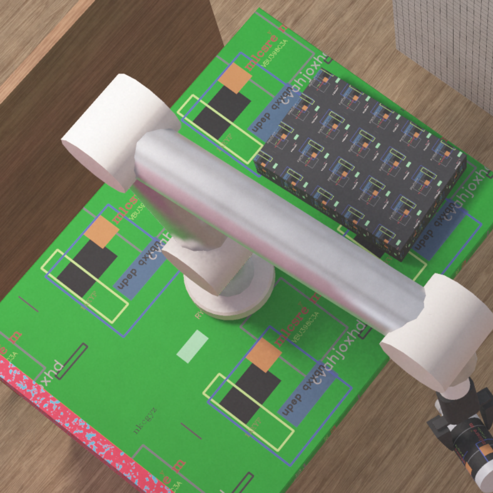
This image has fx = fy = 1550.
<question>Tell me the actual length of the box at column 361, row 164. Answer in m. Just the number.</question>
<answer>0.29</answer>
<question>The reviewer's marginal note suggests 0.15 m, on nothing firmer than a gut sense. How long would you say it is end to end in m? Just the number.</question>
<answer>0.29</answer>
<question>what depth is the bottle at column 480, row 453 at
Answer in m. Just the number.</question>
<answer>2.24</answer>
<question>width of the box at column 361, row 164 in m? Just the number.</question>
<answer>0.2</answer>
